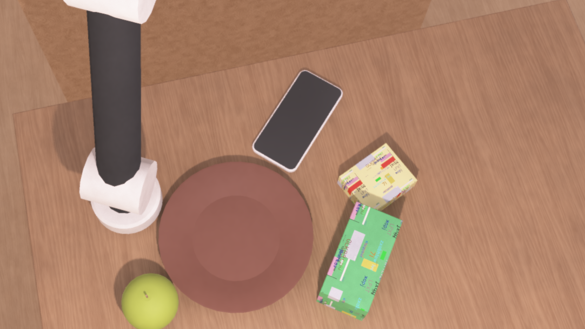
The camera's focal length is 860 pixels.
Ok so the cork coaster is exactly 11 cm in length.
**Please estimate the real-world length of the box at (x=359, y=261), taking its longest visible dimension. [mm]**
around 138 mm

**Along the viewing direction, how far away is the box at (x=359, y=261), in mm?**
The camera is 1096 mm from the box at (x=359, y=261).

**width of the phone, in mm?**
It's about 72 mm across.

